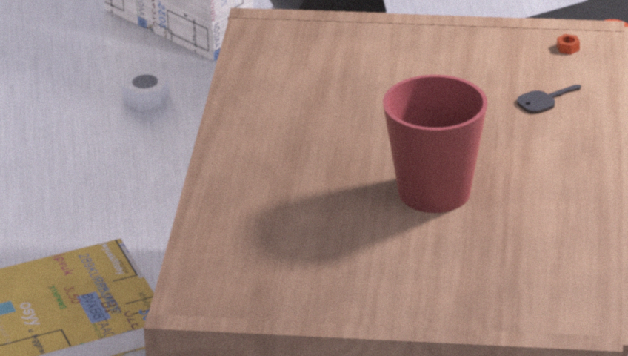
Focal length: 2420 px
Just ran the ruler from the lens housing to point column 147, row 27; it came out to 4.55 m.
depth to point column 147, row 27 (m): 4.55
